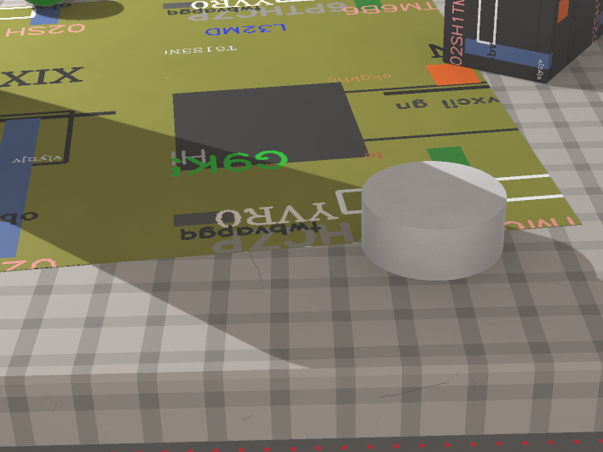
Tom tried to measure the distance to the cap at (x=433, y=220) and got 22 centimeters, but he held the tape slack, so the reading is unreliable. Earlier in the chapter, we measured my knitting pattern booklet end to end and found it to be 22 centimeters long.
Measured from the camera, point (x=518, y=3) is 57 centimeters away.
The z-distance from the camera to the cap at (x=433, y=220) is 42 centimeters.
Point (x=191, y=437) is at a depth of 39 centimeters.
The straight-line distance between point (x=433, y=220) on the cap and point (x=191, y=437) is 12 centimeters.
